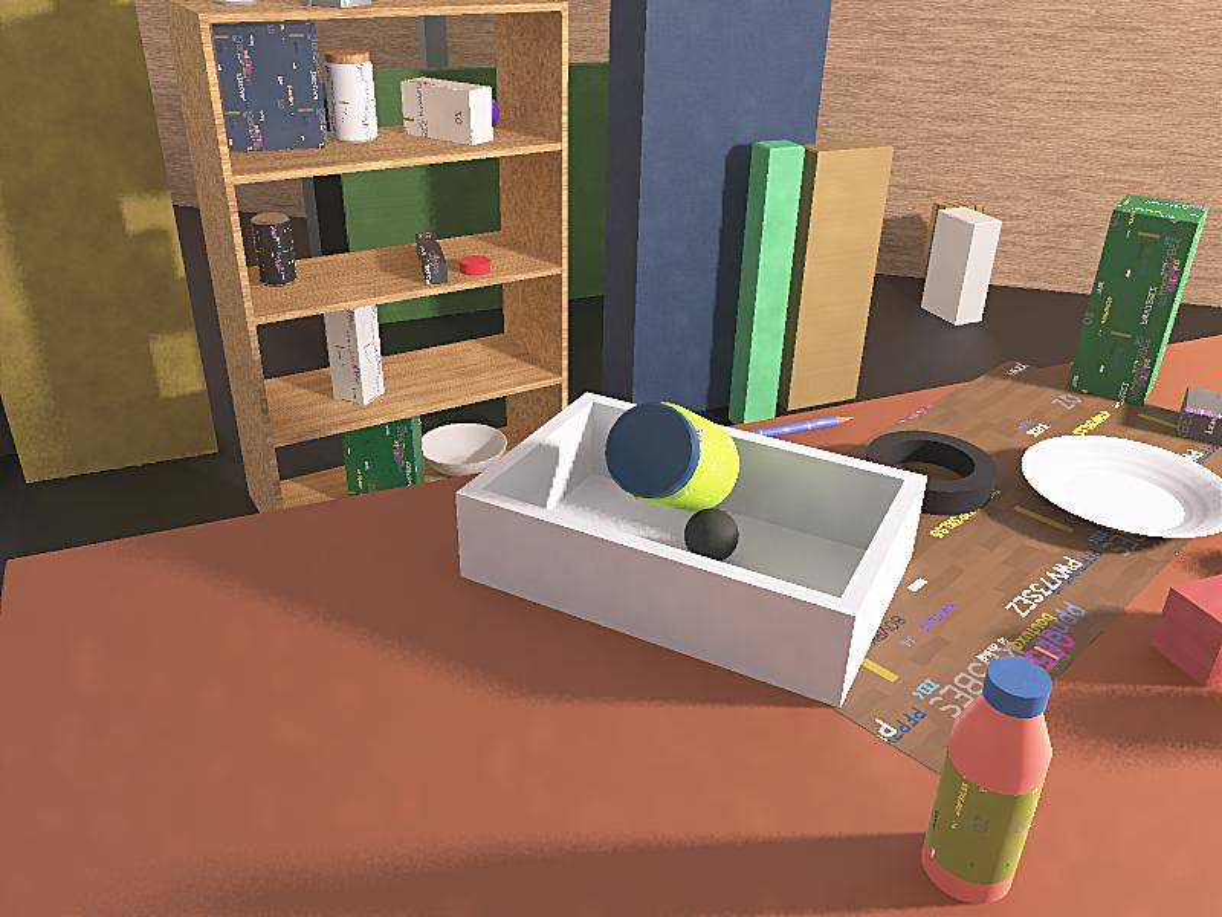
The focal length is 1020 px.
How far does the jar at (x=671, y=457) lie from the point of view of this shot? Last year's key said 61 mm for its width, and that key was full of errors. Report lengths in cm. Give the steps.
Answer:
Actual span ≈ 7.0 cm
Endpoints: (651, 504), (691, 413)
Span in the image = √((691 − 651)² + (504 − 413)²) = 99 px
Depth = focal length × actual span ÷ span in the image = 1020 × 7.0 ÷ 99 = 72.1 cm
